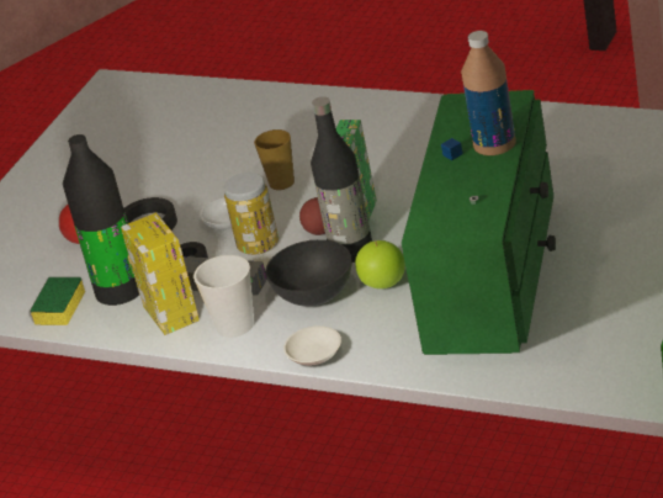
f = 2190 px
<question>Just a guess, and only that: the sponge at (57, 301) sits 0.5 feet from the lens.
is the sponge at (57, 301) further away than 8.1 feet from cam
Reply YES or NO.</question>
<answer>YES</answer>
